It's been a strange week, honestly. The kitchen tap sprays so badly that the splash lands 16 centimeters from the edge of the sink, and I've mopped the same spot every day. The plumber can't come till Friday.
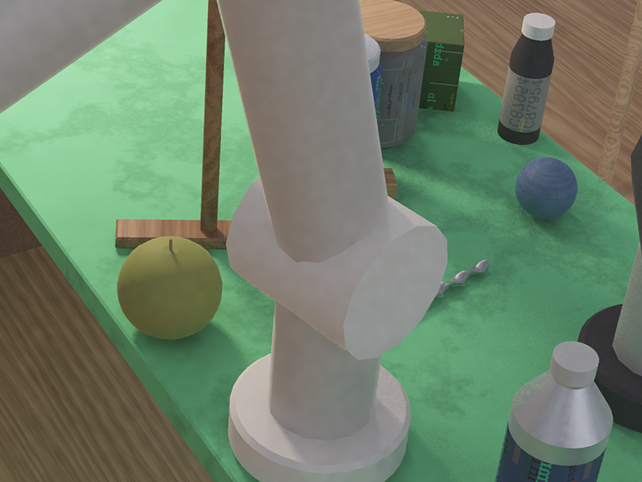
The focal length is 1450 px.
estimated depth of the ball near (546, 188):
130 centimeters
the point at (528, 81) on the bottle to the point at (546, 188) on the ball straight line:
14 centimeters
